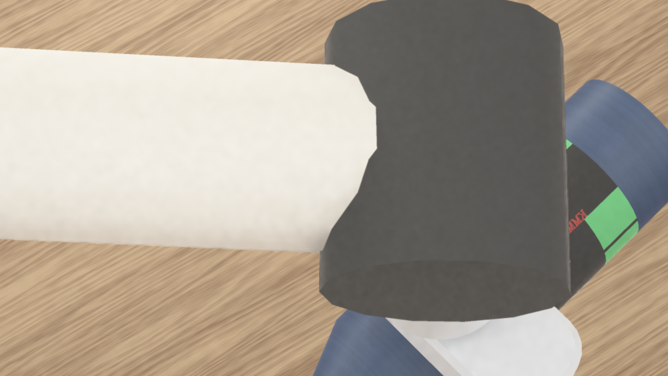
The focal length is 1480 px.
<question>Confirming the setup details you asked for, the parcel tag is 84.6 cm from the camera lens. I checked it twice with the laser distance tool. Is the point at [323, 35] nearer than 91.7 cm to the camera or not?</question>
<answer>No</answer>
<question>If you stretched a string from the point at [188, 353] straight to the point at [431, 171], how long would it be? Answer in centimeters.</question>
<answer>64.9 cm</answer>
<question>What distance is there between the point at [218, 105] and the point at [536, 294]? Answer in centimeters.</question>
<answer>12.7 cm</answer>
